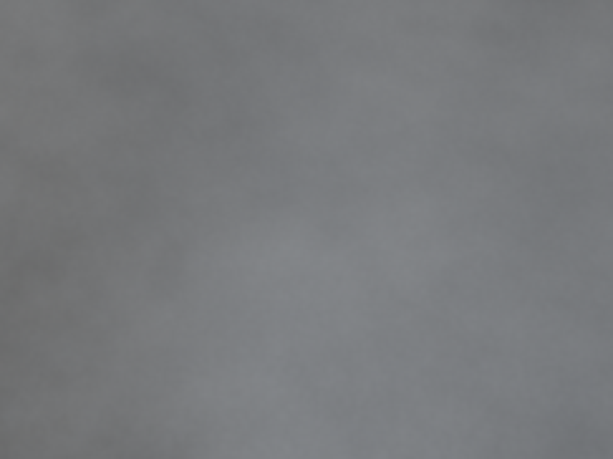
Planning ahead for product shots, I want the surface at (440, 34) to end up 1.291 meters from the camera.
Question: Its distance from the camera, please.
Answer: 0.24 meters

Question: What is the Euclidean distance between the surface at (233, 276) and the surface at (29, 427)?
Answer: 0.044 meters

